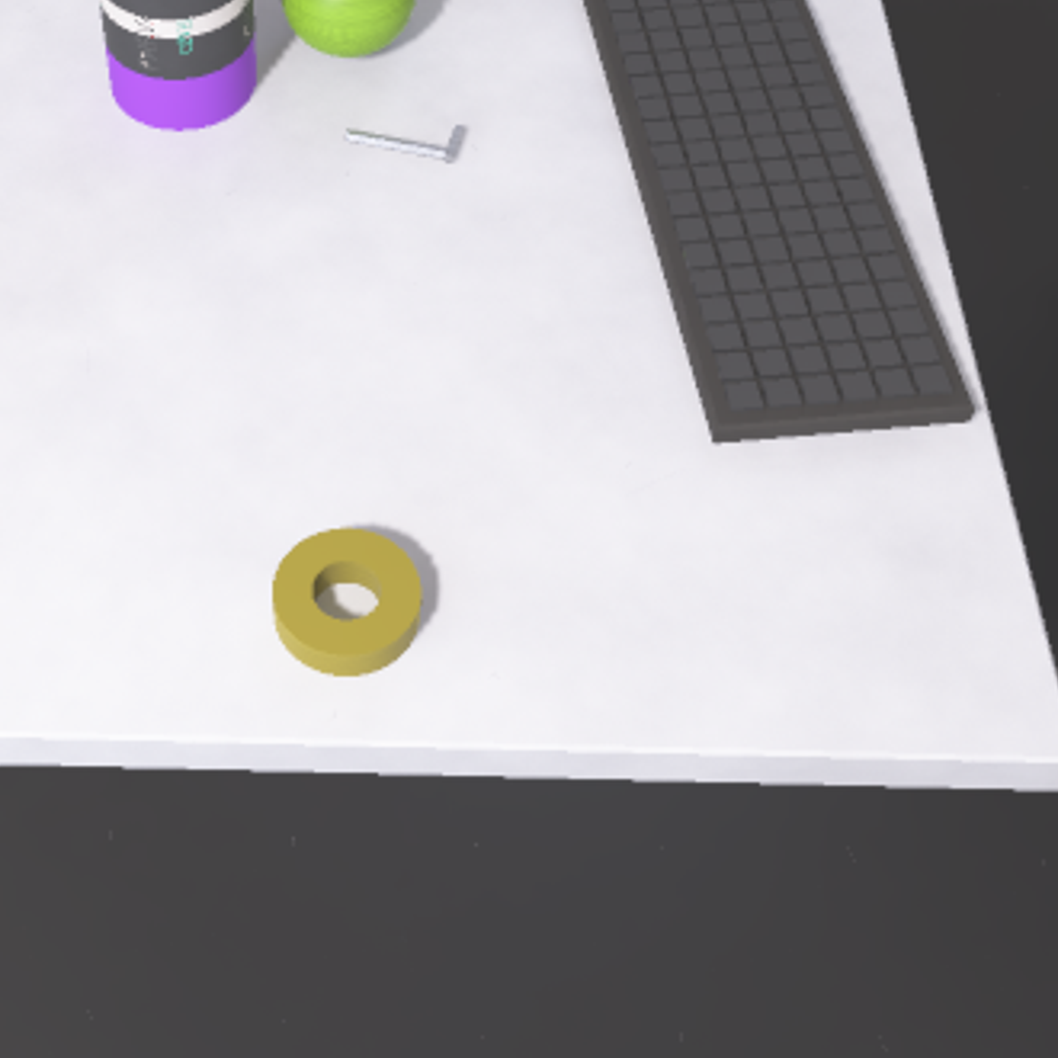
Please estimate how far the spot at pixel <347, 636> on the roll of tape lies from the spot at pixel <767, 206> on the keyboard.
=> Approx. 35.4 centimeters.
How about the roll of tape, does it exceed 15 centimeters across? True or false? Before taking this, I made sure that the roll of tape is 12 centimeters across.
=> False.
